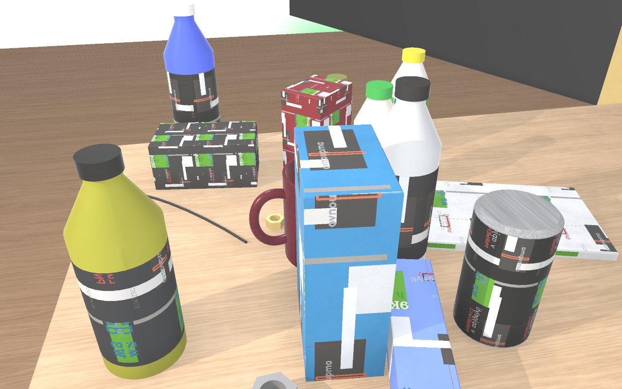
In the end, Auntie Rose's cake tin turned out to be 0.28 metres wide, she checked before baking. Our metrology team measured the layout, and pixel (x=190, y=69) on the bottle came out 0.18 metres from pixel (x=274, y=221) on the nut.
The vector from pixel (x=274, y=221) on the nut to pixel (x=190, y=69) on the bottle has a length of 0.18 metres.
